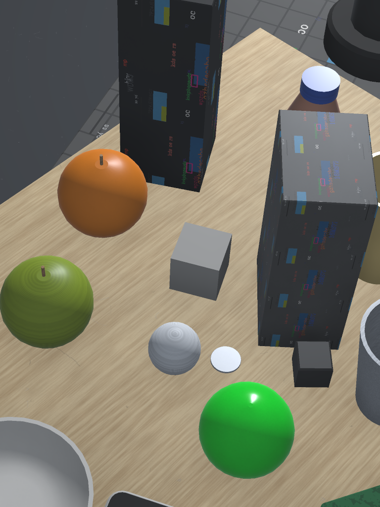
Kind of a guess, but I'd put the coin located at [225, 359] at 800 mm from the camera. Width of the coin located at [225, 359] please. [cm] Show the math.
Depth ≈ 76.7 cm
Endpoints: (210, 359), (240, 359)
Span in the image = 240 - 210 = 30 px
Focal length ≈ 1000 px
True span = depth * span in the image / focal length = 76.7 * 30 / 1000 = 2.3 cm
